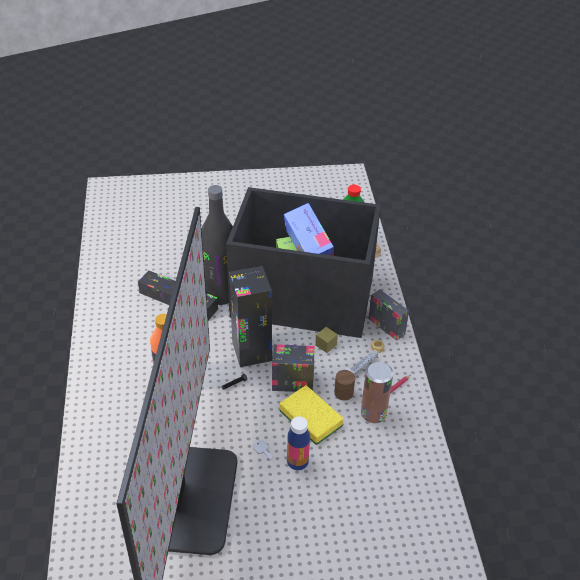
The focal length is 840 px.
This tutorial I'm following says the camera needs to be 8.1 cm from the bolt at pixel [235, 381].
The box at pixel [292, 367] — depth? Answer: Its depth is about 170.1 cm.
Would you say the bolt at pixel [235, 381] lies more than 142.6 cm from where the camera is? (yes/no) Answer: yes
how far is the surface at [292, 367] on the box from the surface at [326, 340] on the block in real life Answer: Approximately 14.4 cm.
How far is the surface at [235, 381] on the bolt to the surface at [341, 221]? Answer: Close to 43.8 cm.
